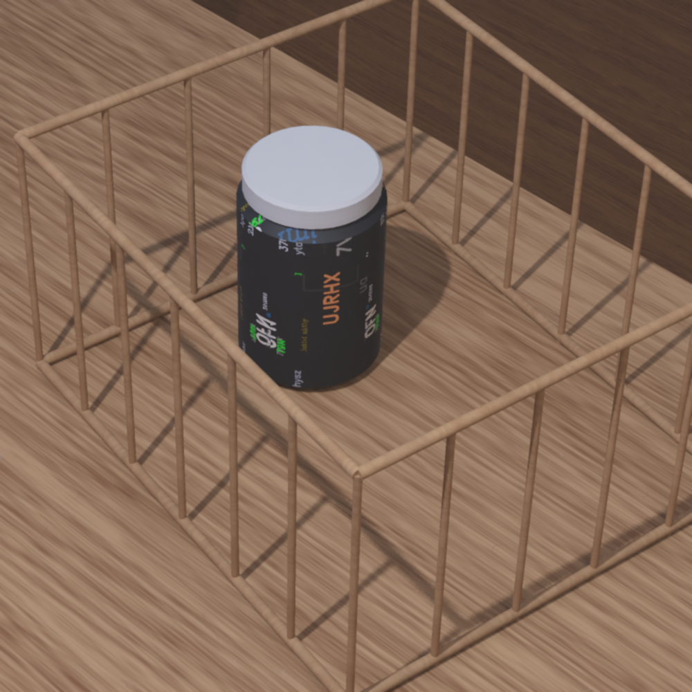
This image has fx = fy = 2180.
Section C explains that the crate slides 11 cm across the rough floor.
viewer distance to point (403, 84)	295.2 cm.
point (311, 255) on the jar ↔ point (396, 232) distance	17.9 cm.
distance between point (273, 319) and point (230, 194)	18 cm.
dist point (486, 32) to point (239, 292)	18.9 cm.
